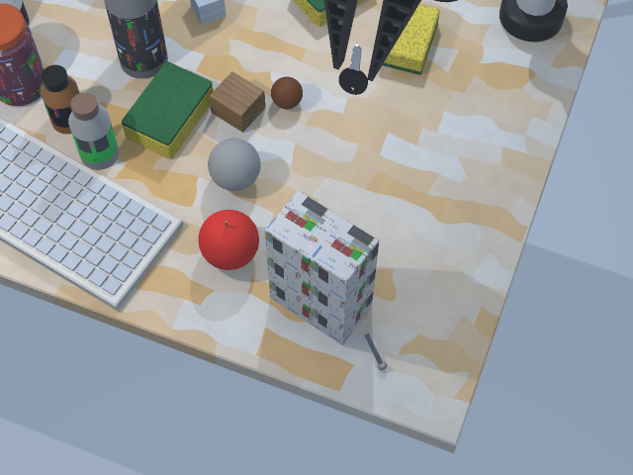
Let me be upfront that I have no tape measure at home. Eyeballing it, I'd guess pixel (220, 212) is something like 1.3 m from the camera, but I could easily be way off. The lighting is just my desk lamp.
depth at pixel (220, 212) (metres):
1.24
